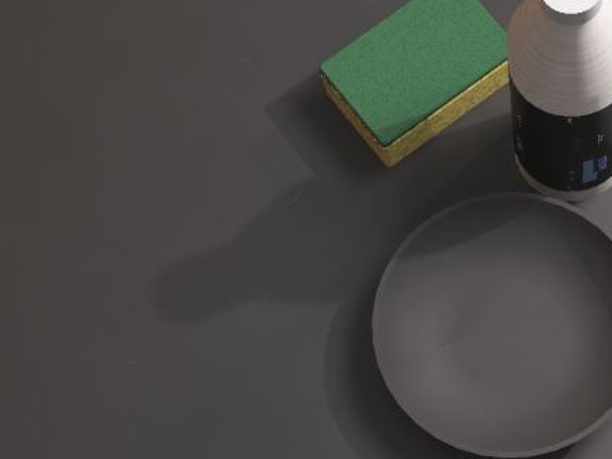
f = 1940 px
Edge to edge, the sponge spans 0.07m.
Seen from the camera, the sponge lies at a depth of 1.05m.
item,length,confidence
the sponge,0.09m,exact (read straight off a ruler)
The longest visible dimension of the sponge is 0.09m.
